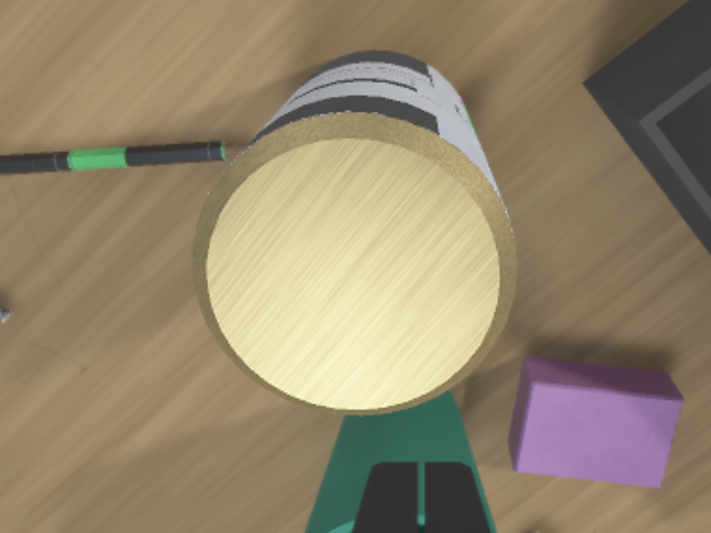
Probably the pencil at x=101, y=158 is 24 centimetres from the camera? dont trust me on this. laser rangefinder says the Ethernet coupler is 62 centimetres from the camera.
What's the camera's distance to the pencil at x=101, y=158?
It's about 27 centimetres away.

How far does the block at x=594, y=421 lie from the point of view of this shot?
It's roughly 28 centimetres from the lens.

